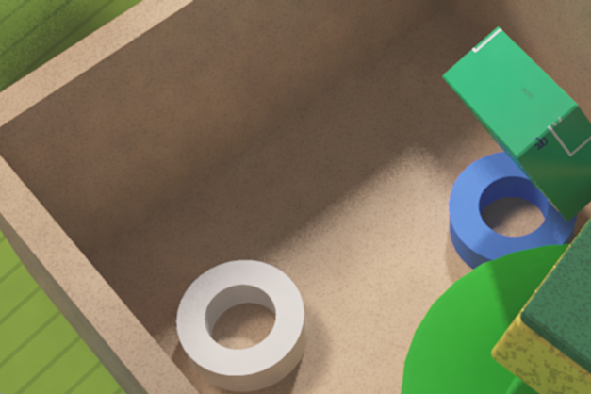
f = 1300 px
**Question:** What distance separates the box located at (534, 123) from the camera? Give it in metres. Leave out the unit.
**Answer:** 0.5

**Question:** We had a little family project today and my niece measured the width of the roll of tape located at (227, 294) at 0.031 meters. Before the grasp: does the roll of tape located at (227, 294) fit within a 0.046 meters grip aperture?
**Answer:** yes

